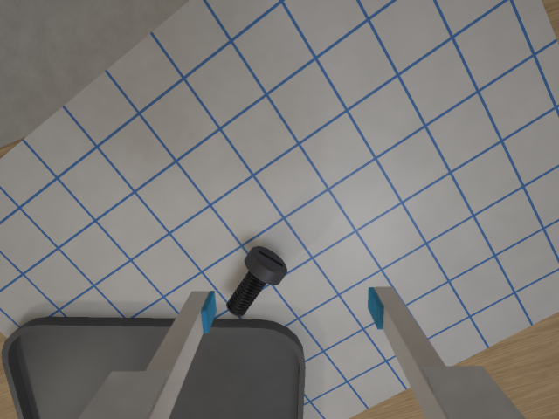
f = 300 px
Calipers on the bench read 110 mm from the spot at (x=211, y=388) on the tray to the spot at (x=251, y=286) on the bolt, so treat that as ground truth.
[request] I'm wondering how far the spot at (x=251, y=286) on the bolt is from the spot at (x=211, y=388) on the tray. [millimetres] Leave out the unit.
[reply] 110
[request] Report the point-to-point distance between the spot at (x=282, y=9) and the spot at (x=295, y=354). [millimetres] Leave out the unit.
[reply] 234
